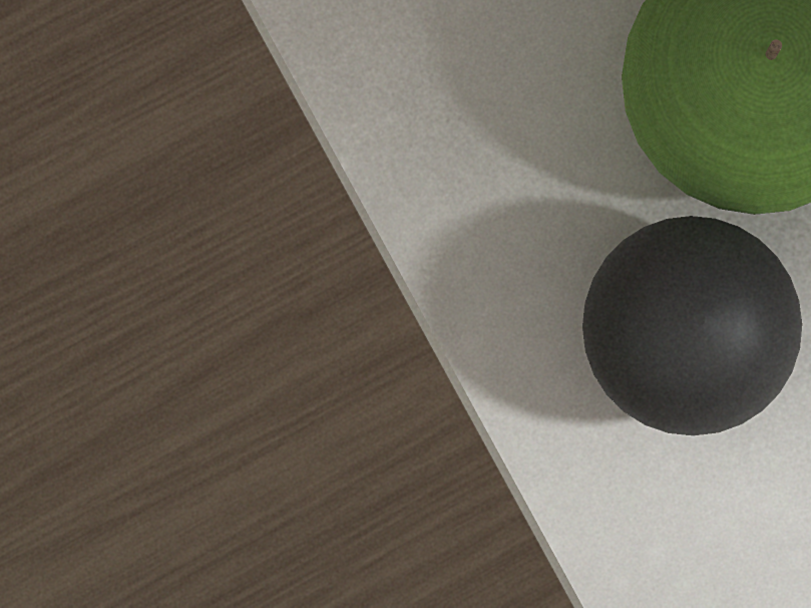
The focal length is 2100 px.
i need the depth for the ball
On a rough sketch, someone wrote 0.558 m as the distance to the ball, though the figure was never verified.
About 0.453 m
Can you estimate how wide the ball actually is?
About 0.049 m
